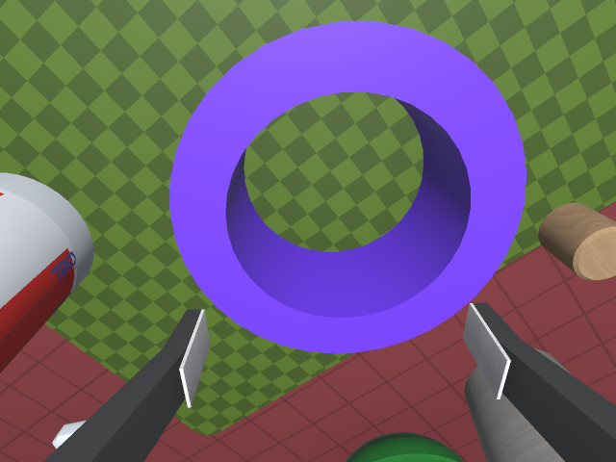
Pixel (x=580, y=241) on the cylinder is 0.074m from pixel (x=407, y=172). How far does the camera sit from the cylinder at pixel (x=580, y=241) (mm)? 155
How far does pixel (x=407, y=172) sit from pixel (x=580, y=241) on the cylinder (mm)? 74
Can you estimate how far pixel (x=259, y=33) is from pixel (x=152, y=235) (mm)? 98
